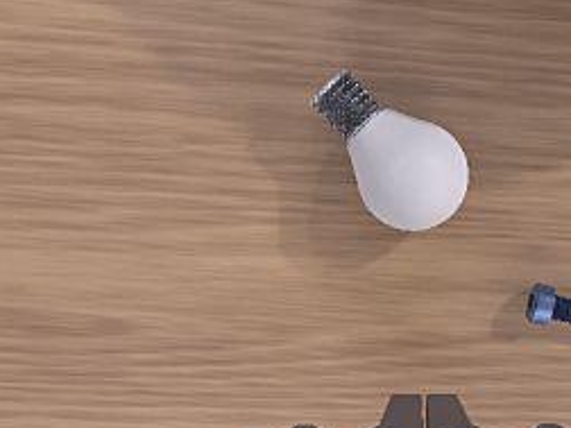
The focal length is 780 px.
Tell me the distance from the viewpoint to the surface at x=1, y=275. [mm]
195 mm
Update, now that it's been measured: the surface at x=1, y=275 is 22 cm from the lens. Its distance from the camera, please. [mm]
220 mm
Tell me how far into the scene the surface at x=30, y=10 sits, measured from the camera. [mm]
216 mm
